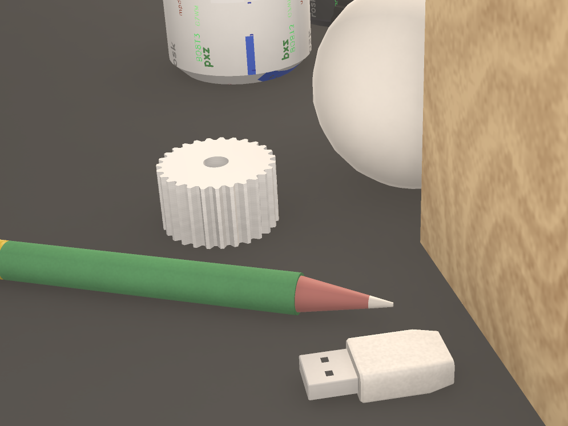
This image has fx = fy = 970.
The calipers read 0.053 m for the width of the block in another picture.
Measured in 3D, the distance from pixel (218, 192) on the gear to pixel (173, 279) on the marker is 0.034 m.
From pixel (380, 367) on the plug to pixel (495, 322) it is 0.034 m.
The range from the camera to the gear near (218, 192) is 0.284 m.
